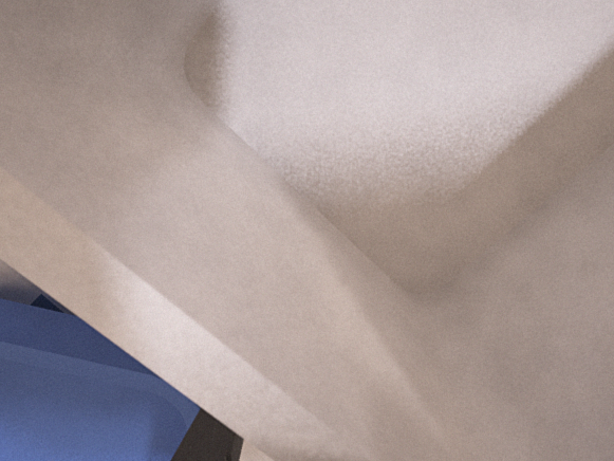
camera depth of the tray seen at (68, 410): 14.3 centimetres
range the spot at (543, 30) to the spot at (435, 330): 8.1 centimetres
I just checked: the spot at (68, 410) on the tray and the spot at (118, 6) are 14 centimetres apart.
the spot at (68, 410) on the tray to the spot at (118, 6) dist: 14 centimetres
